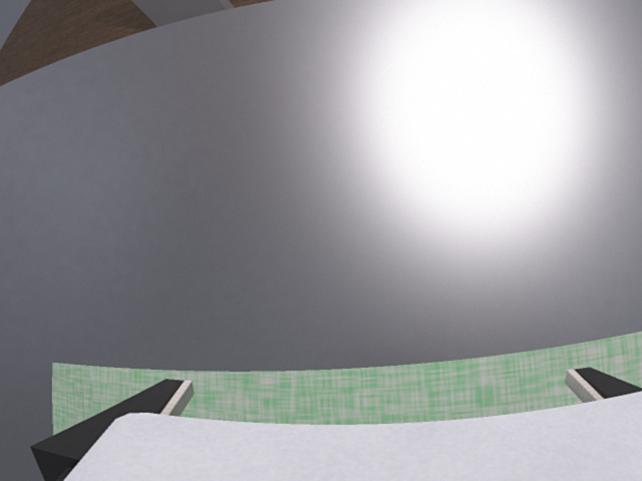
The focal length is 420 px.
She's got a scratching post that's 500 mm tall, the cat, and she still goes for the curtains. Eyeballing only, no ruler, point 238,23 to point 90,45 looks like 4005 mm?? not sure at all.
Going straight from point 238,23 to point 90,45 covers 2473 mm.
